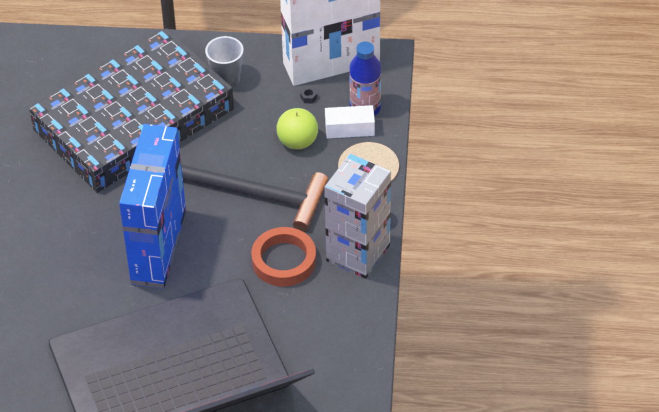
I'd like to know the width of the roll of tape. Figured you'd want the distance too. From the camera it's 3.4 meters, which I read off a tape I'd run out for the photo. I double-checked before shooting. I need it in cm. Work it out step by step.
Distance from the camera ≈ 340.0 cm (from the question)
Opposite edges: (252, 256), (315, 256)
Size in the image = 315 - 252 = 63 px
Focal length ≈ 2070 px
Real size = distance from the camera · size in the image / focal length = 340.0 · 63 / 2070 = 10.3 cm
